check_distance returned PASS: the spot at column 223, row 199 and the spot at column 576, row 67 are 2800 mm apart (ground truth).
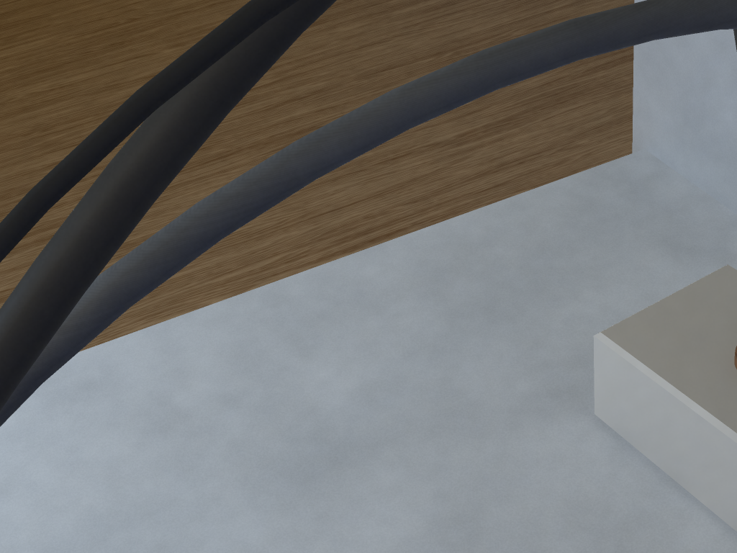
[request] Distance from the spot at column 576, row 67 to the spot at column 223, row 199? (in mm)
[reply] 2800 mm
